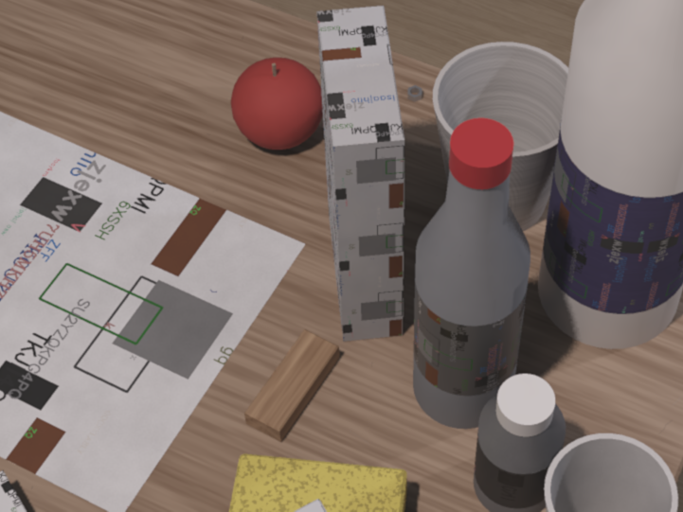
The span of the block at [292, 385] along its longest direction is 2.6in.
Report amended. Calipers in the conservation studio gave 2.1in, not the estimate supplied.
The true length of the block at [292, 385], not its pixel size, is 2.1in.
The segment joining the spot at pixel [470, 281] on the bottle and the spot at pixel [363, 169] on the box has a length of 2.5in.
